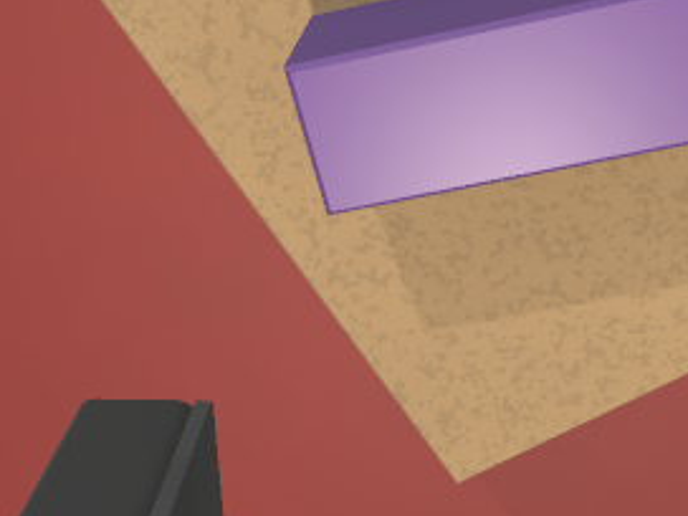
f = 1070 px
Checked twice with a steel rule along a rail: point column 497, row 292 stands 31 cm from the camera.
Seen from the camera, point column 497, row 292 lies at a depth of 31 cm.
